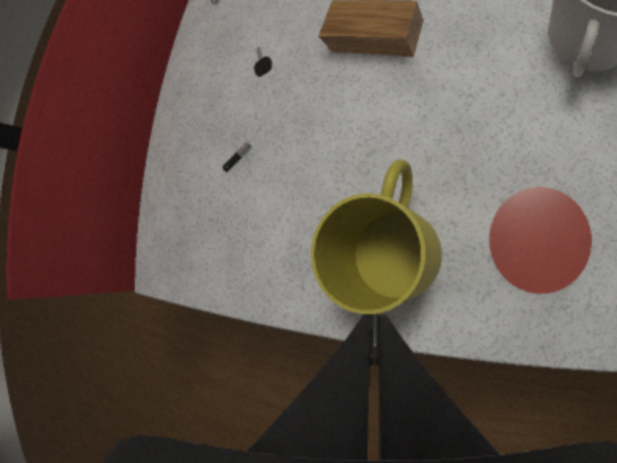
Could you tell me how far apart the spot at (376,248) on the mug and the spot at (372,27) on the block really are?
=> 22.8 cm
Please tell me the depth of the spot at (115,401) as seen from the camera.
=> 169.1 cm
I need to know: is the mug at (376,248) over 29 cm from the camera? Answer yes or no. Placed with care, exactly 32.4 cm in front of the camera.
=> Yes
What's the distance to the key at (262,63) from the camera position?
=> 40.8 cm
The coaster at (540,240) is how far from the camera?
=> 25.6 cm
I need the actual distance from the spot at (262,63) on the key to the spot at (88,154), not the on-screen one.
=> 29.4 cm
